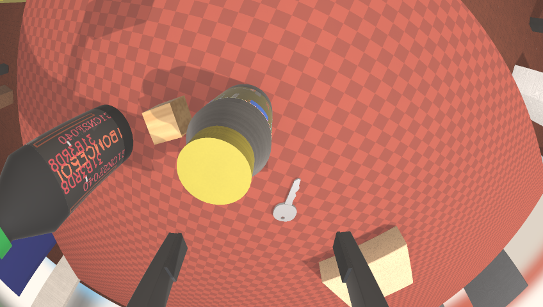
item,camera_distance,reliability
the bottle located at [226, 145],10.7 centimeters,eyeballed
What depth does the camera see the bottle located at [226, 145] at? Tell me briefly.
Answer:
The bottle located at [226, 145] sits 7.2 centimeters from the camera.
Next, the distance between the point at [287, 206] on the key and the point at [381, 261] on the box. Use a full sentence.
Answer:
A string stretched from the point at [287, 206] on the key to the point at [381, 261] on the box would measure 13.4 centimeters.
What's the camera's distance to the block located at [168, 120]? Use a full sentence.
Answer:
Relative to the camera, the block located at [168, 120] sits at a depth of 13.5 centimeters.
